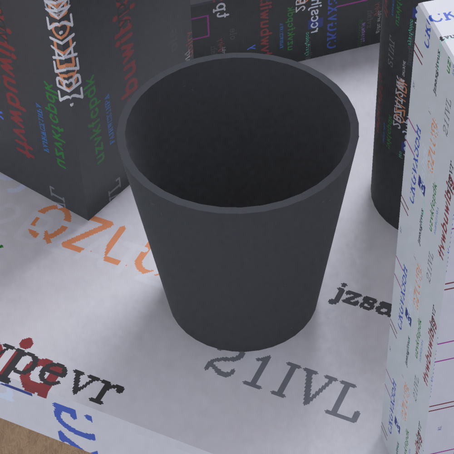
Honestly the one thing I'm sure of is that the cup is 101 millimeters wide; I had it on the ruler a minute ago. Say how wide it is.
101 millimeters

